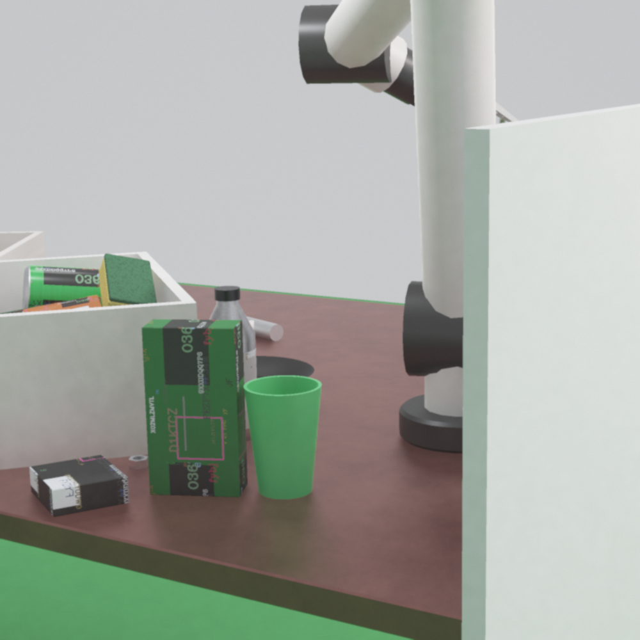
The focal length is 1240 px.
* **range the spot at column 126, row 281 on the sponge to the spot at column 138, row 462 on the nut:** 27 centimetres
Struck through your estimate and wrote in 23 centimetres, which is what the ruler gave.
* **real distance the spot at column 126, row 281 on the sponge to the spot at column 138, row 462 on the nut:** 23 centimetres
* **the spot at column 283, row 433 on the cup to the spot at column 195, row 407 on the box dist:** 8 centimetres
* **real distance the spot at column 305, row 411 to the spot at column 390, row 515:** 11 centimetres
